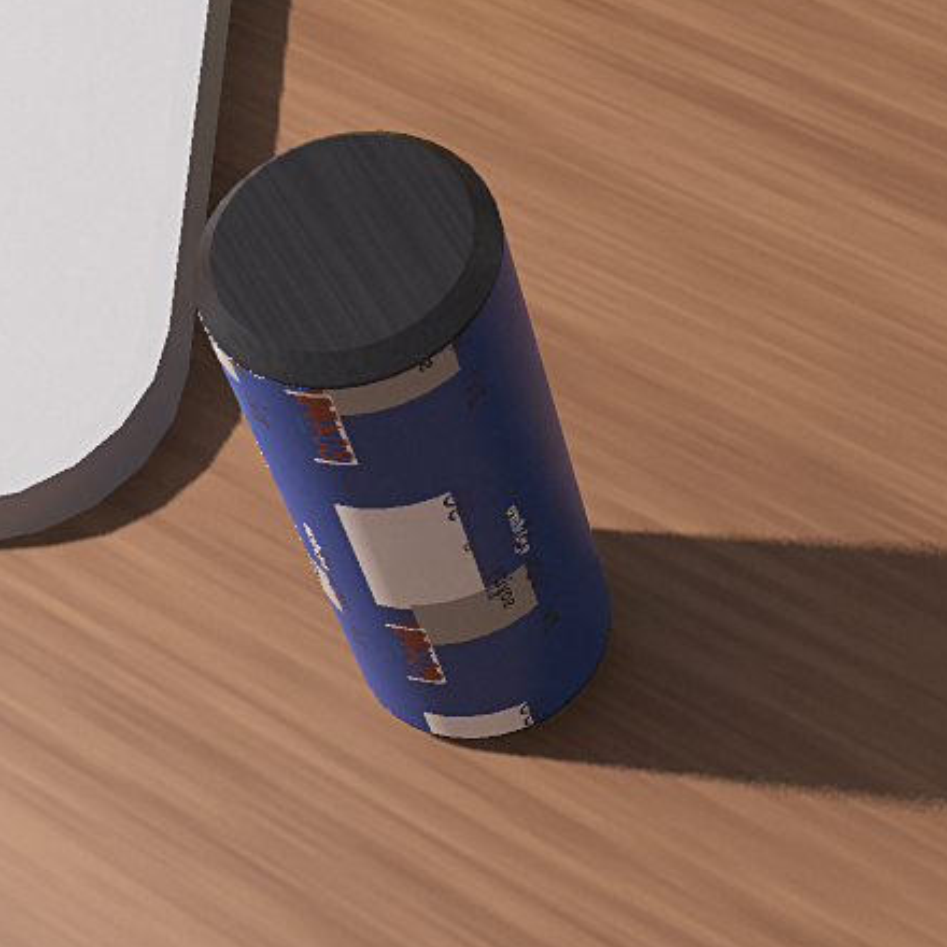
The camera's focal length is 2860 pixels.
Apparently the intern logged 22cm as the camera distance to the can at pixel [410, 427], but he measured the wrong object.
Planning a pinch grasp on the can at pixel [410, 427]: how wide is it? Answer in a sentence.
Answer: The can at pixel [410, 427] has a width of 5.1cm.
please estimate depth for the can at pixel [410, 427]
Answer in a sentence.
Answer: The camera is separated from the can at pixel [410, 427] by 47.6cm.
